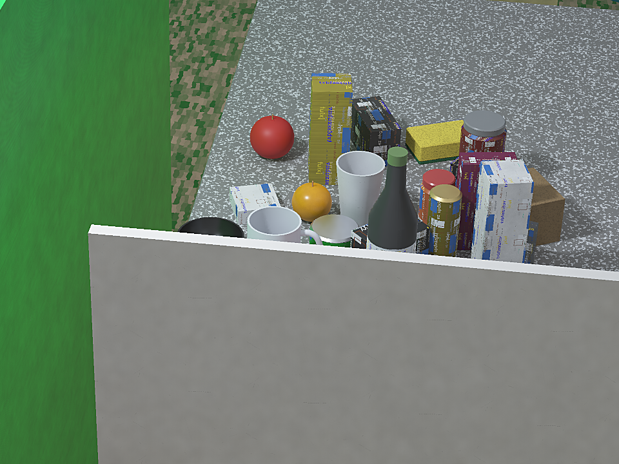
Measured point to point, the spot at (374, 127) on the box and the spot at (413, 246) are 0.49 metres apart.
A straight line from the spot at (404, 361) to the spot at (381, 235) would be 0.43 metres long.
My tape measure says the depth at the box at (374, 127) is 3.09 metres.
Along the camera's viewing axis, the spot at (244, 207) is 2.94 metres out.
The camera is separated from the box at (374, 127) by 3.09 metres.
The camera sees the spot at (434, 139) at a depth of 3.14 metres.
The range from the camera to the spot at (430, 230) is 2.83 metres.
